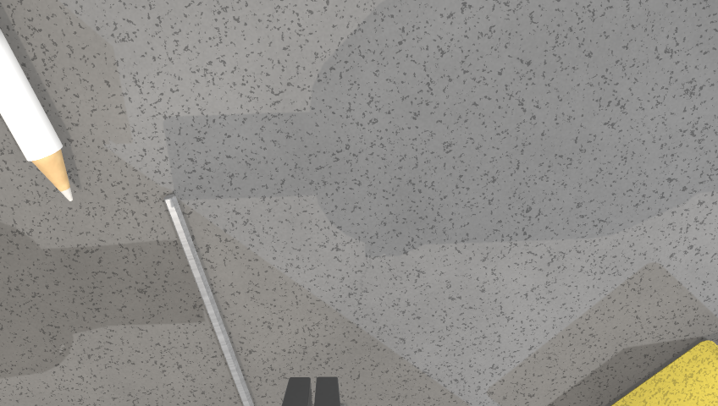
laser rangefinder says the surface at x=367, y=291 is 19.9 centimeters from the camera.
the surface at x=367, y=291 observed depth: 19.9 centimeters
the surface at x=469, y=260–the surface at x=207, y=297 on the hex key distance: 8.4 centimeters
